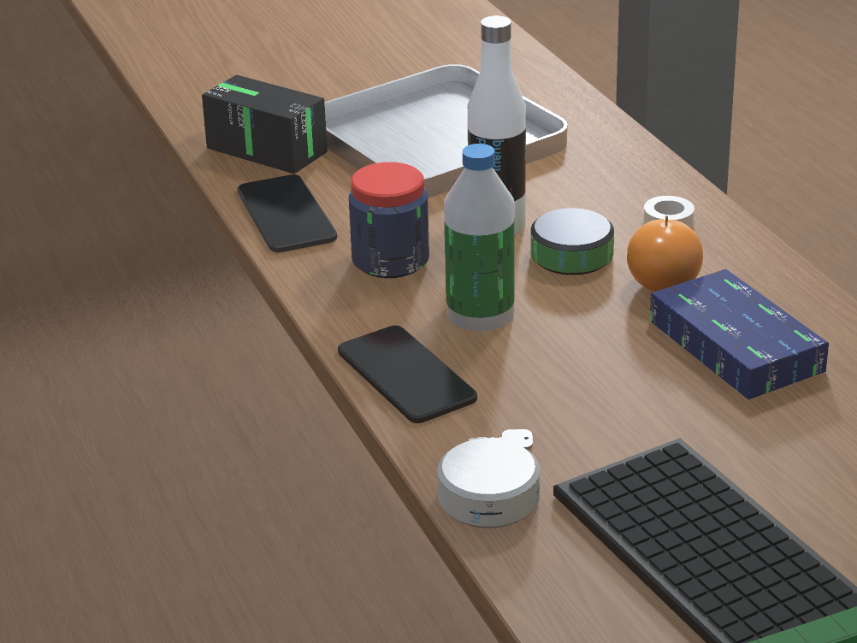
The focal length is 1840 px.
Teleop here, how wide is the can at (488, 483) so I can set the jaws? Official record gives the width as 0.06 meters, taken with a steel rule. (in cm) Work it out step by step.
Physical span ≈ 6.0 cm (given)
No estimate is needed, so the answer is 6.0 cm.
